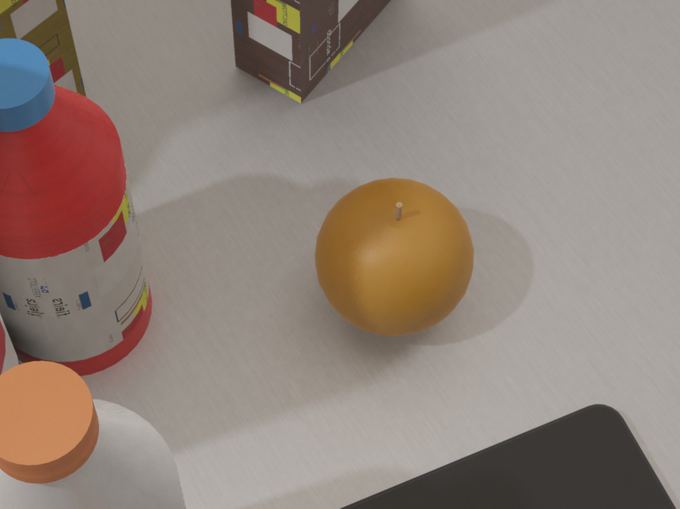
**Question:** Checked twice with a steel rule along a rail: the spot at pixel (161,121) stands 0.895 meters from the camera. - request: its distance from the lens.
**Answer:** From what you told me, 0.895 meters.

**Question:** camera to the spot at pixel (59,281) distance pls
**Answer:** 0.712 meters.

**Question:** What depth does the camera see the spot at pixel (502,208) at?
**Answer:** The camera is 0.866 meters from the spot at pixel (502,208).

